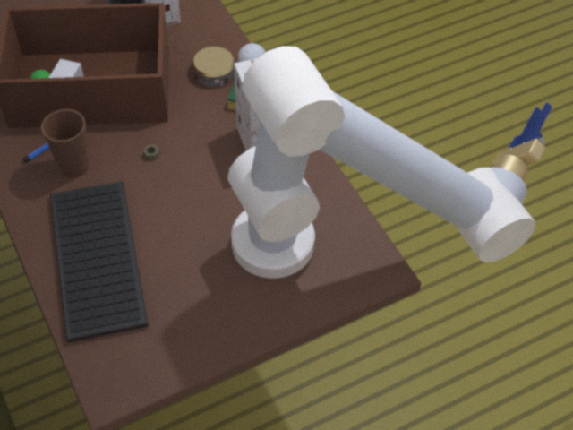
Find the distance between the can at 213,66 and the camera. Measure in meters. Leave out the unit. 1.81
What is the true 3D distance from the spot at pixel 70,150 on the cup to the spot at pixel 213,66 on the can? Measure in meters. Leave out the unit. 0.35
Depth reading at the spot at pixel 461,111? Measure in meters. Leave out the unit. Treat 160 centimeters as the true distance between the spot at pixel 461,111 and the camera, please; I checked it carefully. 1.6
